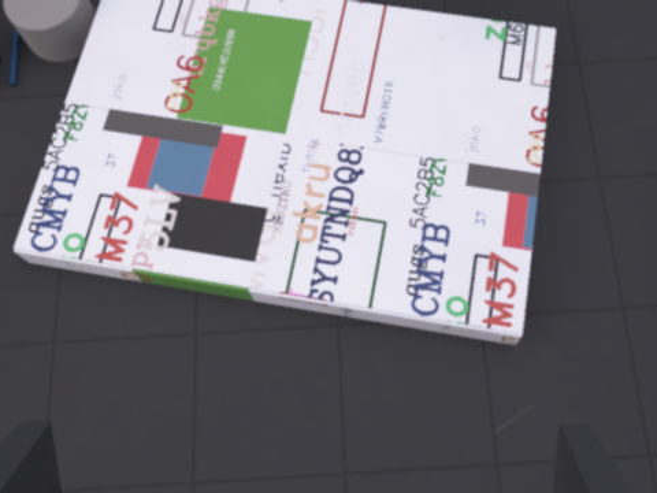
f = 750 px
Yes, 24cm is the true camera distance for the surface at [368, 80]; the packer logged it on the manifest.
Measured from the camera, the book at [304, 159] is 23cm away.
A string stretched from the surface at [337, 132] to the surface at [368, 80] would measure 2cm.
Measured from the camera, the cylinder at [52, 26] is 25cm away.
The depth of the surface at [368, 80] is 24cm.
